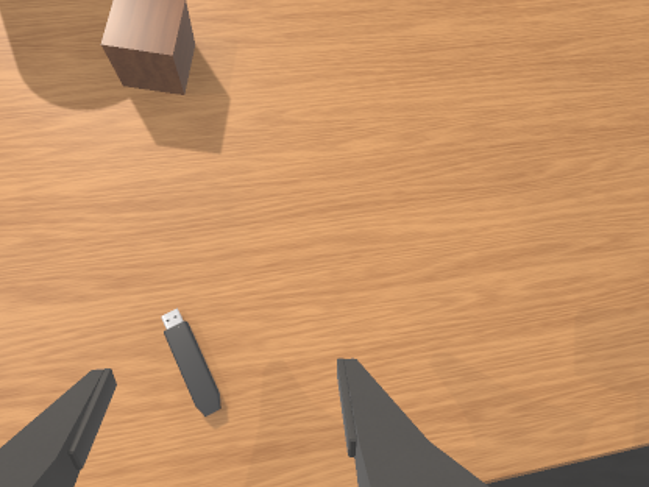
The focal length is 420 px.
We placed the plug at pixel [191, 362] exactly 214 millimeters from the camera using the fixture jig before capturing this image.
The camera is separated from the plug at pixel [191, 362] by 214 millimeters.
